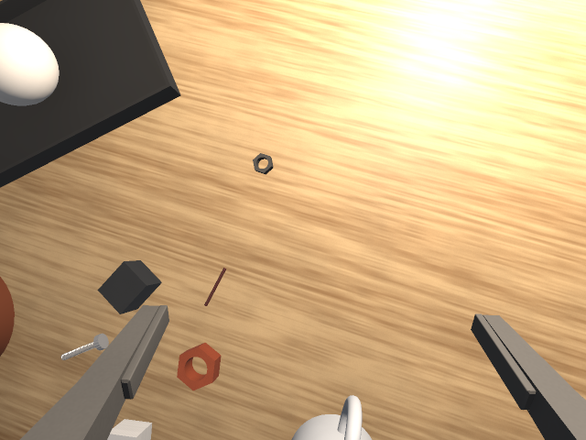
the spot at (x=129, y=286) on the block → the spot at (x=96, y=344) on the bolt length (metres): 0.067
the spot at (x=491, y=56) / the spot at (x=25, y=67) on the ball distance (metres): 0.399
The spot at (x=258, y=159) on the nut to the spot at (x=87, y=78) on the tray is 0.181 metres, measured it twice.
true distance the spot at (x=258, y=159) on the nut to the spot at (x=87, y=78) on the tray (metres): 0.181
